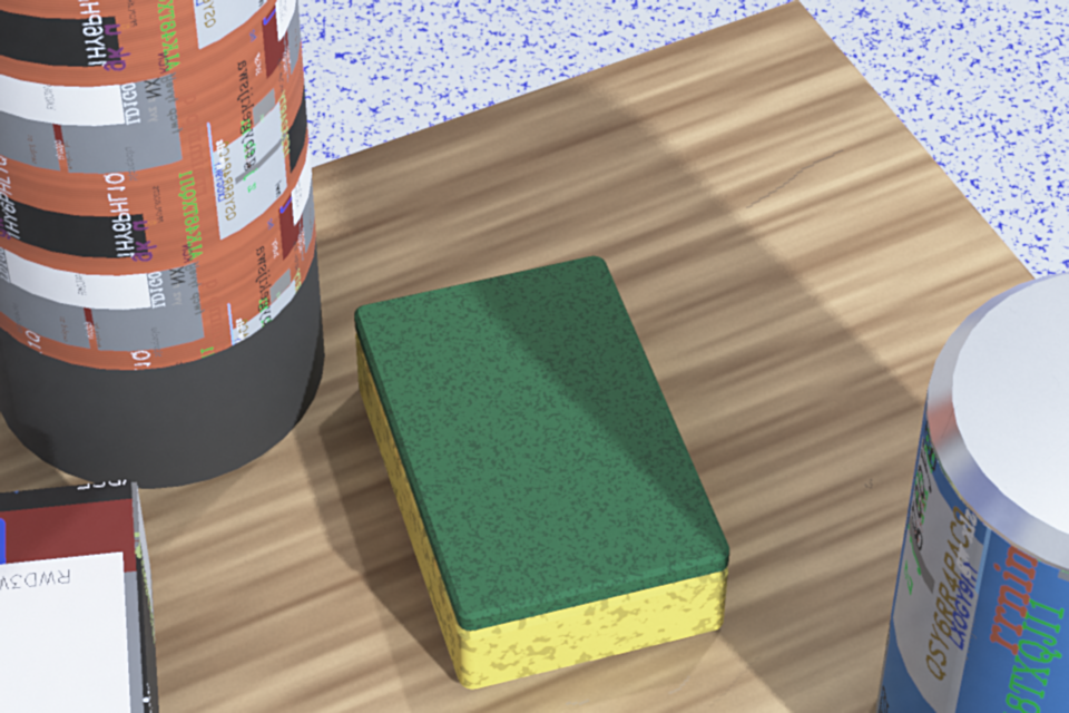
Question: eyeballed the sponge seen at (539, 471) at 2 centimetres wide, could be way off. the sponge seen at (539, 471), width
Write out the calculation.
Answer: Depth ≈ 61.3 cm
Edge pixels: (402, 514), (674, 420)
Size in pixels = sqrt((674 - 402)^2 + (514 - 420)^2) = 288 px
Focal length ≈ 2870 px
Actual size = depth * size in pixels / focal length = 61.3 * 288 / 2870 = 6.2 cm
